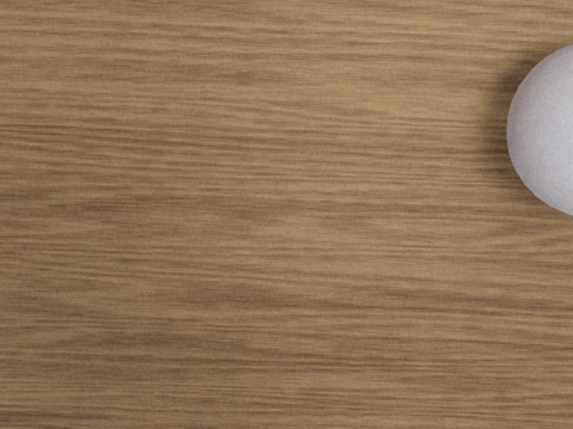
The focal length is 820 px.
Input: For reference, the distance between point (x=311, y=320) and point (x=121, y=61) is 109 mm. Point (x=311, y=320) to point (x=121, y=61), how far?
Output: I get 109 mm.
